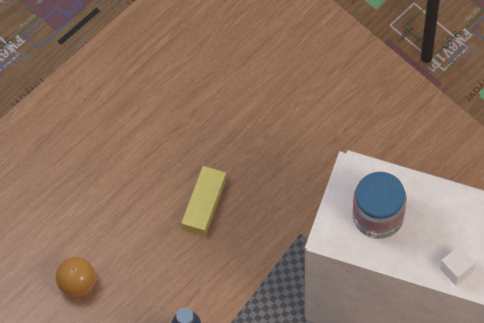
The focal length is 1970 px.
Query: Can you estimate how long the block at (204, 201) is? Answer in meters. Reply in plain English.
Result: 0.13 m.
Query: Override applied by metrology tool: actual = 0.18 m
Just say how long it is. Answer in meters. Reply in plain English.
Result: I'll go with the given 0.18 m.
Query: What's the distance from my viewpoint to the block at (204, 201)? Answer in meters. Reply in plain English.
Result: That's 5.22 m.
